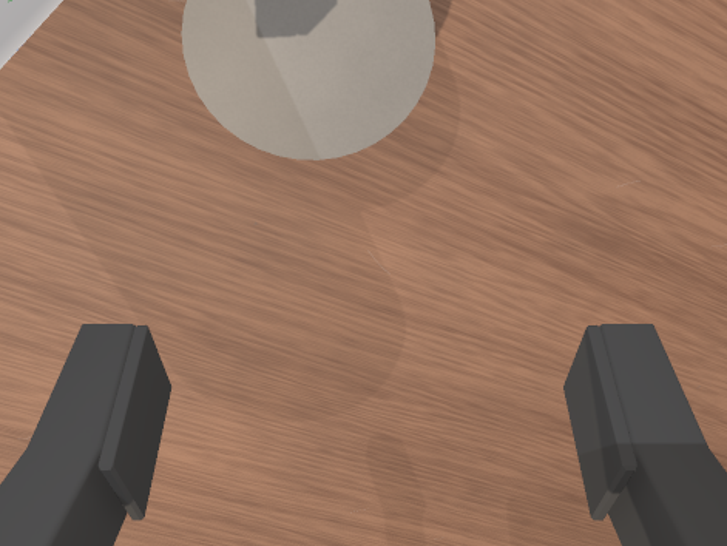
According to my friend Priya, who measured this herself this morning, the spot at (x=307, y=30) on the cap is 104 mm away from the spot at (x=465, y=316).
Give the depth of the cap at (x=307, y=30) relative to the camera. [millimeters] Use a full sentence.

The depth at the cap at (x=307, y=30) is 138 mm.

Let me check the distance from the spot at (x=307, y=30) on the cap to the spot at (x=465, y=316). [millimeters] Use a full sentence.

The Euclidean distance from the spot at (x=307, y=30) on the cap to the spot at (x=465, y=316) measures 104 mm.

